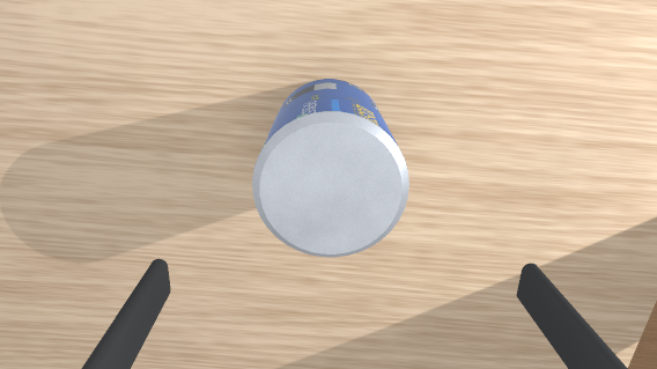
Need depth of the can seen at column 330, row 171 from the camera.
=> It's 7.9 inches away.
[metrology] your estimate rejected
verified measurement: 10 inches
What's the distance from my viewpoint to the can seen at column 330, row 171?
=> It's 10 inches.
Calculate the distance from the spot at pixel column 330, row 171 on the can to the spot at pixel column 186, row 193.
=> Straight line: 8.1 inches.
